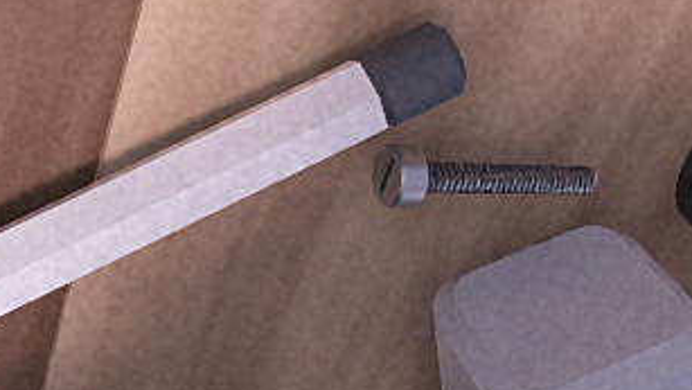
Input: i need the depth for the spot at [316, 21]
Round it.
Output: 10 centimeters.
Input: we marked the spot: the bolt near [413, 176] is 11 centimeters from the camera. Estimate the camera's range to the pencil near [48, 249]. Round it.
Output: 9 centimeters.
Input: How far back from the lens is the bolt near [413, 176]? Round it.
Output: 11 centimeters.
